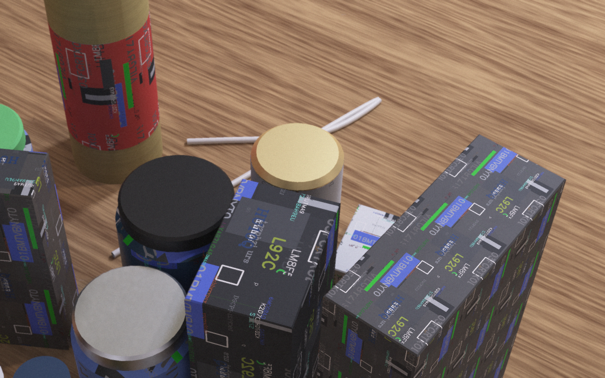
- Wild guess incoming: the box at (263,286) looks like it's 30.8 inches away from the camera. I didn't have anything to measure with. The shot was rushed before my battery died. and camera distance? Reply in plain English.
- The range from the camera to the box at (263,286) is 23.8 inches.
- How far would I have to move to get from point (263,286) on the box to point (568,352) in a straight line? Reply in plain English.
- The distance from point (263,286) on the box to point (568,352) is 11.1 inches.
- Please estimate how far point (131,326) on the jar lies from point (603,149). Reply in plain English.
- Straight-line distance, point (131,326) on the jar to point (603,149): 18.7 inches.
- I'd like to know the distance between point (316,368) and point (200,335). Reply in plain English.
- A string stretched from point (316,368) to point (200,335) would measure 5.5 inches.
